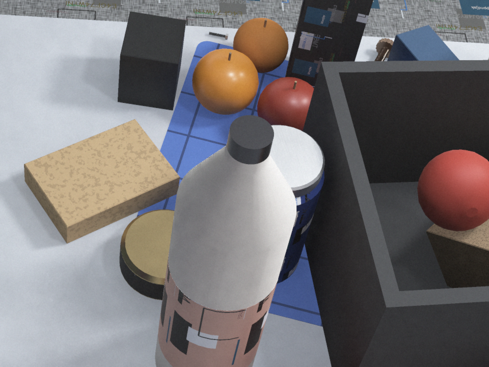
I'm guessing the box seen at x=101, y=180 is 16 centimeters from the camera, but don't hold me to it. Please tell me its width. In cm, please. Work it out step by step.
Distance ≈ 101.4 cm
Endpoints: (84, 140), (120, 219)
Apparent size = √((120 - 84)² + (219 - 140)²) = 87 px
Focal length ≈ 1030 px
Actual size = distance · apparent size / focal length = 101.4 · 87 / 1030 = 8.6 cm
